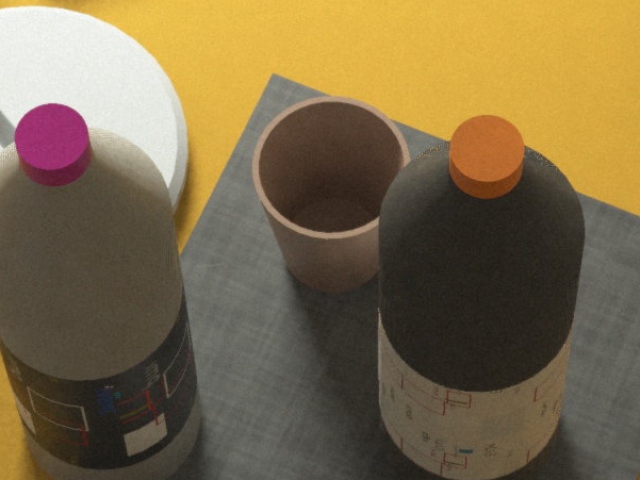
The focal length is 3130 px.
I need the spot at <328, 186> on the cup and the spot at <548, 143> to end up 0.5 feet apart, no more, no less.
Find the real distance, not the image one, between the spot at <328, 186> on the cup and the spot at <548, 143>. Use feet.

0.4 feet

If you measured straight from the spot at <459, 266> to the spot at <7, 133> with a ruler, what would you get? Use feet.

1.1 feet

